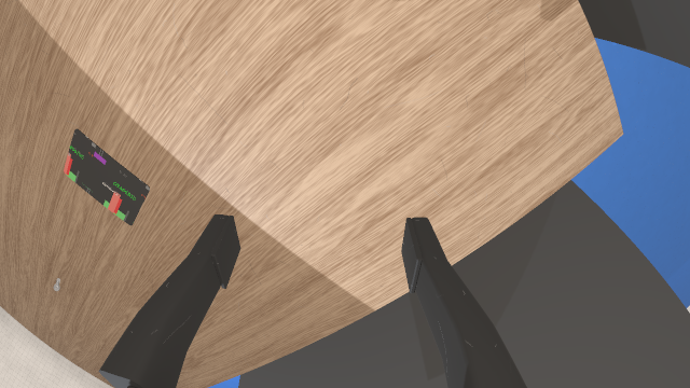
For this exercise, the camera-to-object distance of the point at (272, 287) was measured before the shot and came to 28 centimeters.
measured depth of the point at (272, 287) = 28 centimeters
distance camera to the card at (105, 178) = 21.2 centimeters
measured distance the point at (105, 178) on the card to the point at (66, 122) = 5.9 centimeters
